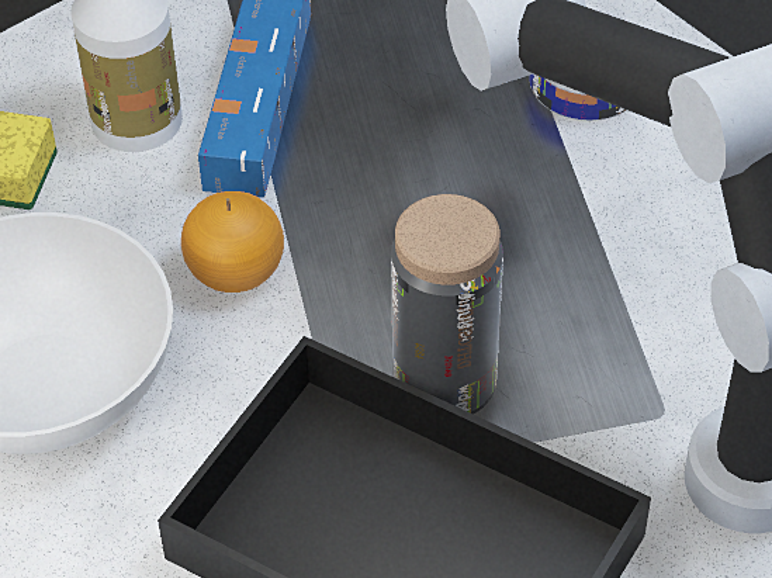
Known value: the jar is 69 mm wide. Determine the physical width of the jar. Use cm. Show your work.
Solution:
Actual span ≈ 6.9 cm (given)
Answer: 6.9 cm
